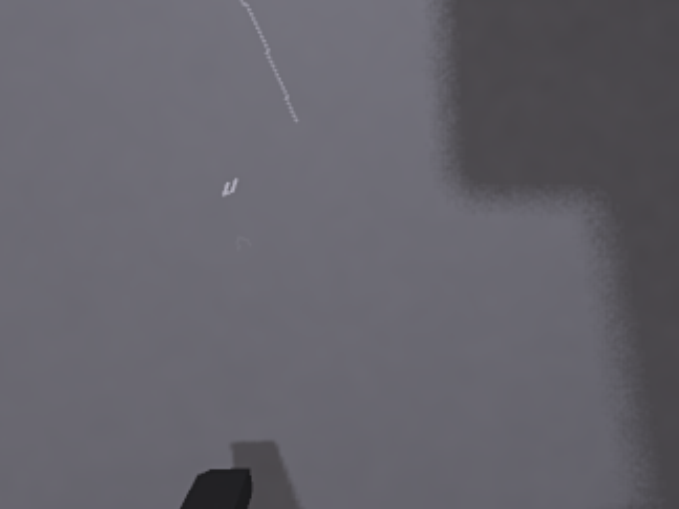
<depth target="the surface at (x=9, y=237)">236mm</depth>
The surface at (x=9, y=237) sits 236mm from the camera.
